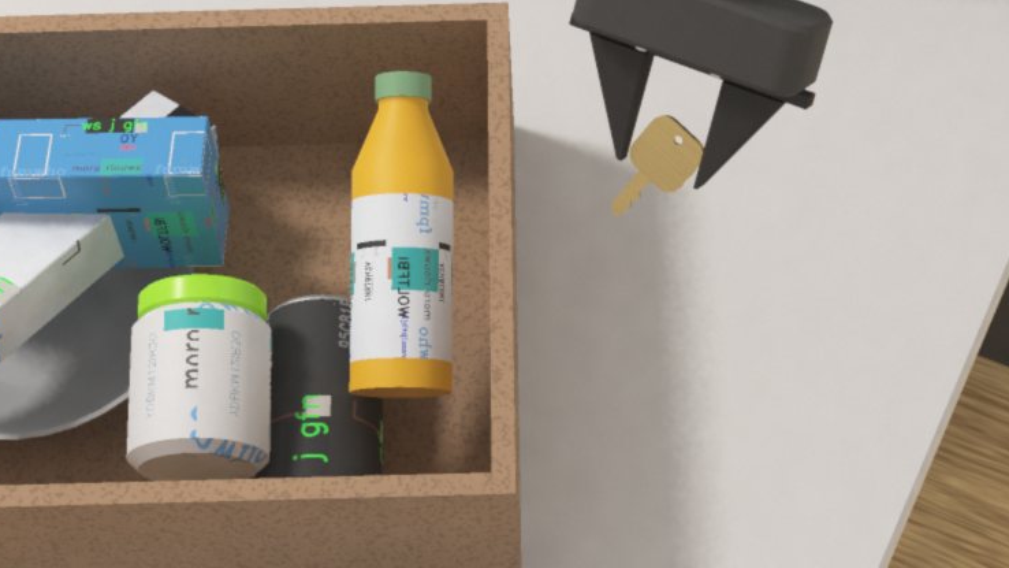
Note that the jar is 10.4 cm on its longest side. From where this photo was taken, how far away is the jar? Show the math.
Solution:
Physical size = 10.4 cm (given)
Endpoints: (198, 479), (201, 275)
Size in pixels = sqrt((201 - 198)**2 + (479 - 275)**2) = 204 px
Focal length ~ 2630 px
Distance = focal length * physical size / size in pixels = 2630 * 10.4 / 204 = 134.1 cm
